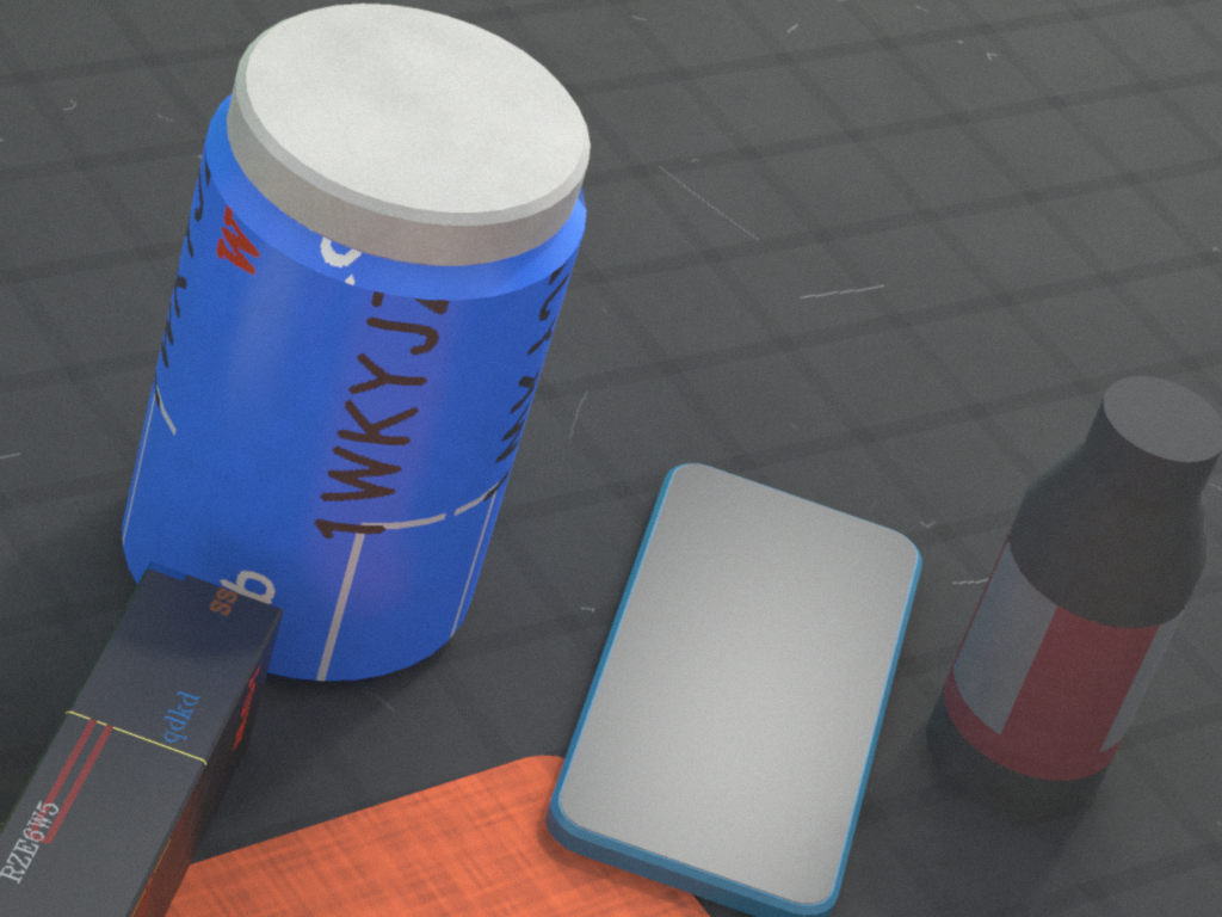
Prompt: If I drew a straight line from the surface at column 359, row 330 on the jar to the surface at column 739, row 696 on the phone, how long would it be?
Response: 15.6 centimetres

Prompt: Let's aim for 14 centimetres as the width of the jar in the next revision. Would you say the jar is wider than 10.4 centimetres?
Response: No

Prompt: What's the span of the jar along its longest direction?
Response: 16.1 centimetres

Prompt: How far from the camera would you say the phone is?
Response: 89.3 centimetres

